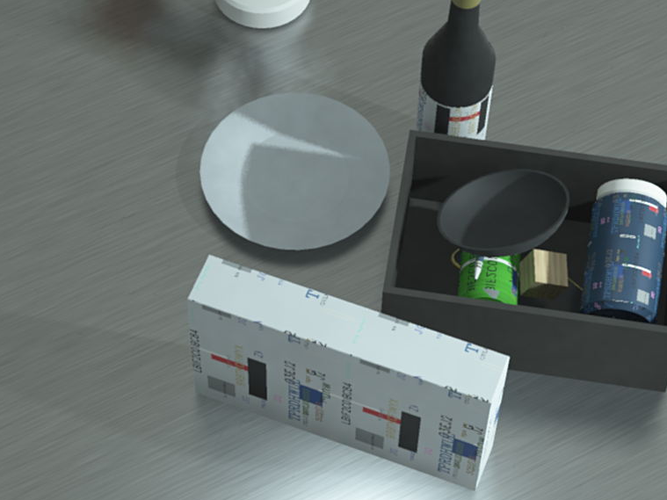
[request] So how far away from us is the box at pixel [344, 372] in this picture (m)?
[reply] 1.88 metres
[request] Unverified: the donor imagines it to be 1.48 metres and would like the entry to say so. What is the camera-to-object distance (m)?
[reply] 1.88 metres
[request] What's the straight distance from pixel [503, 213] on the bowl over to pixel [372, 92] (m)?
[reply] 0.27 metres
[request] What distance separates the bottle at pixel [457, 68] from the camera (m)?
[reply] 2.01 metres
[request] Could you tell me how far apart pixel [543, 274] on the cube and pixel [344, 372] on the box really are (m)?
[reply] 0.26 metres
